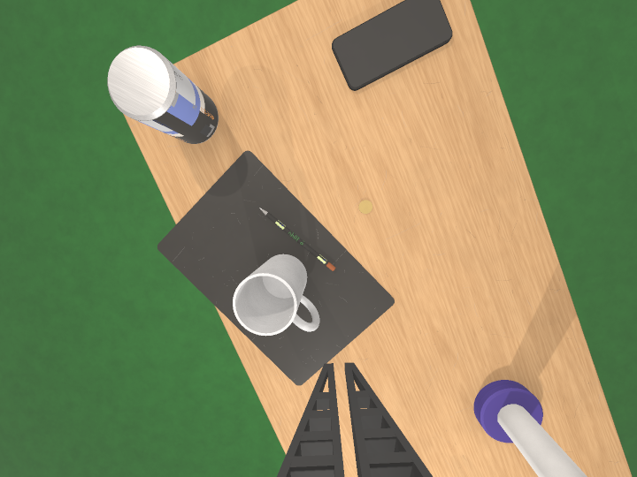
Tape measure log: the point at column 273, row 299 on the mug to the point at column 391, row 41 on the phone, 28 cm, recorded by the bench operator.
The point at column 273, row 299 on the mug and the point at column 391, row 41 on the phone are 28 cm apart.
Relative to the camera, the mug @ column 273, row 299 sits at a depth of 27.7 cm.
